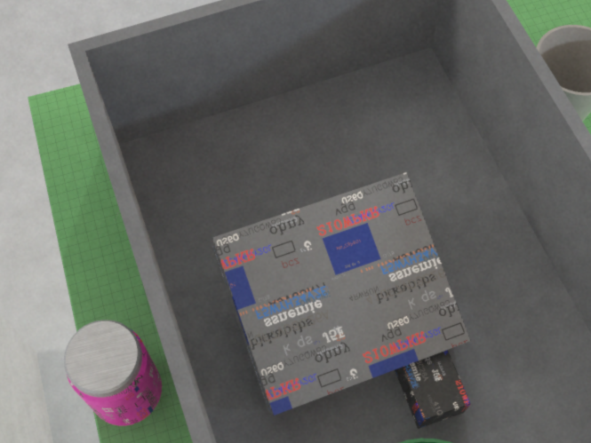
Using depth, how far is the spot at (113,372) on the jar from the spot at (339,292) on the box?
about 0.208 metres
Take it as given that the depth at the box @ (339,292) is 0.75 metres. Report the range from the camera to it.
0.75 metres
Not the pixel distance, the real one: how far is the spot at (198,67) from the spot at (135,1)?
about 1.289 metres
